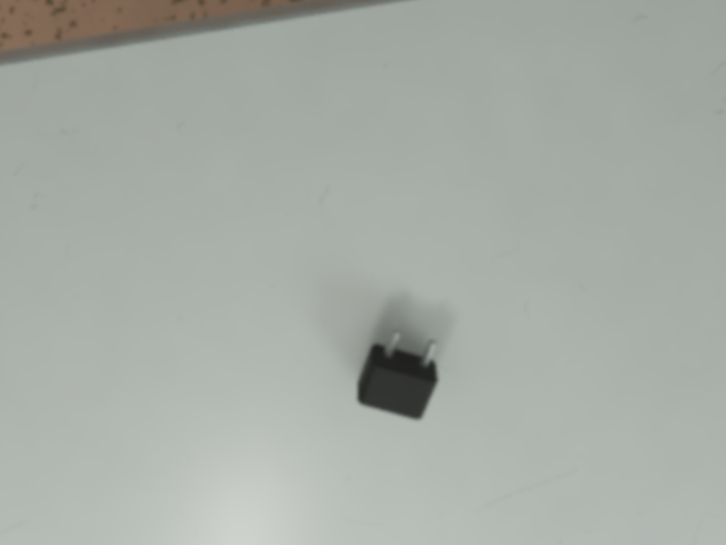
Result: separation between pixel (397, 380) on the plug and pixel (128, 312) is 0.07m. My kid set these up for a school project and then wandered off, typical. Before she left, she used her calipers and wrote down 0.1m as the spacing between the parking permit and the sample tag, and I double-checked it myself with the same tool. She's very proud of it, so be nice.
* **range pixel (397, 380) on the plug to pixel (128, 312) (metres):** 0.07
